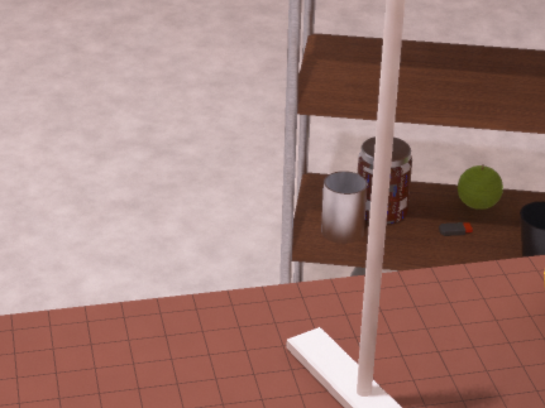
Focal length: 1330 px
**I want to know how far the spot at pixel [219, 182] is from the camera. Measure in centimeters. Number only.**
285.2

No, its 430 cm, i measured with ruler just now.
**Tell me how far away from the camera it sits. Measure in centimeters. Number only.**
430

